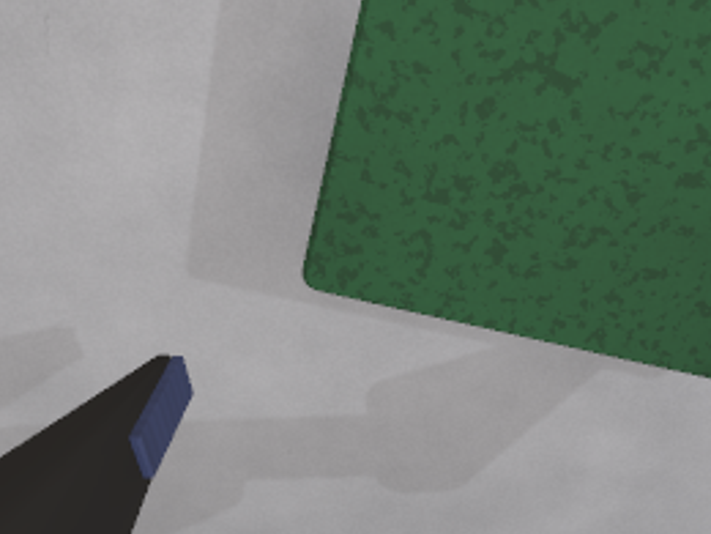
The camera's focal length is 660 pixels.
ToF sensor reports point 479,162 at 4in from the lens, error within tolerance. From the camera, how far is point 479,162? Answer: 4in
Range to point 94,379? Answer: about 7in
